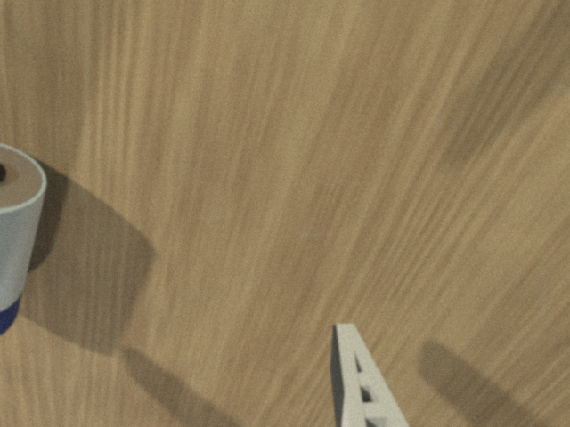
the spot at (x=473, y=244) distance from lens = 5.3 inches
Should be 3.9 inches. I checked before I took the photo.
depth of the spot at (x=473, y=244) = 3.9 inches
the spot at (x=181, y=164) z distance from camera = 3.4 inches
